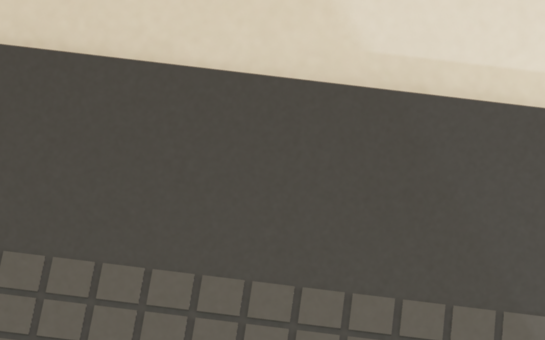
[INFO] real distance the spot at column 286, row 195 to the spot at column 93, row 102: 0.088 m
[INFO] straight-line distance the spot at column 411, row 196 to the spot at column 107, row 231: 0.118 m
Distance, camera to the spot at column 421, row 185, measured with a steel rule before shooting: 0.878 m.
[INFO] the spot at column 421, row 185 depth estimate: 0.878 m
